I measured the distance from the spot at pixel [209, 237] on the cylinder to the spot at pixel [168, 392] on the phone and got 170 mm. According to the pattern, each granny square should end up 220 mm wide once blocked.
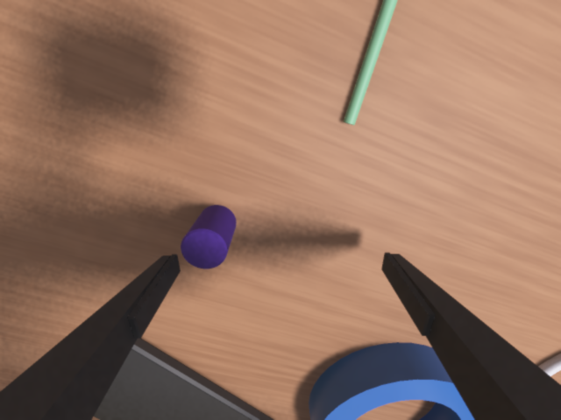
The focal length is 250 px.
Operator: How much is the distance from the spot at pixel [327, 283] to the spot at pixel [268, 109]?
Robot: 129 mm
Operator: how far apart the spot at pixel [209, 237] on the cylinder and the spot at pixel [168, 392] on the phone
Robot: 170 mm
